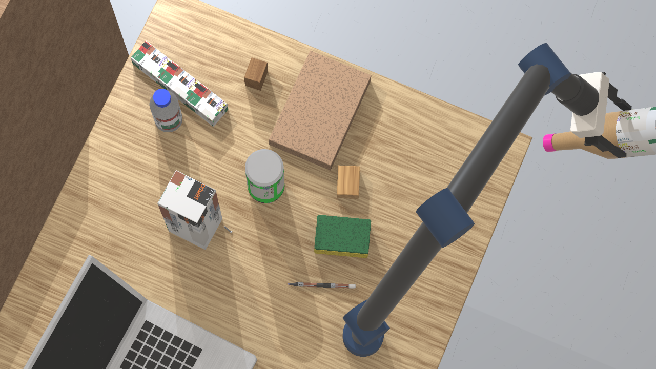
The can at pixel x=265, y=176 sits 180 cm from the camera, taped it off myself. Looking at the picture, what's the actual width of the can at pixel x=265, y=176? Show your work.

Depth: about 180.0 cm (as stated)
Edge pixels: (246, 177), (283, 175)
Apparent size = sqrt((283 - 246)^2 + (177 - 175)^2) = 37 px
Focal length: about 1370 px
Physical size = depth * apparent size / focal length = 180.0 * 37 / 1370 = 4.9 cm
